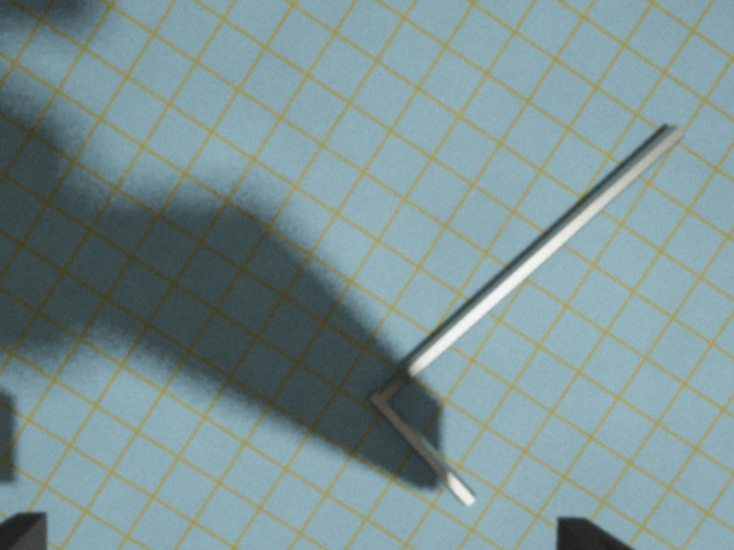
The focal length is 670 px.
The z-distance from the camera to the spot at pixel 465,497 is 5.2 inches.
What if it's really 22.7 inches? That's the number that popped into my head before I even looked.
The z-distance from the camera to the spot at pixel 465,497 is 5.2 inches.
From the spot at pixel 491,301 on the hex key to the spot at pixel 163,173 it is 2.6 inches.
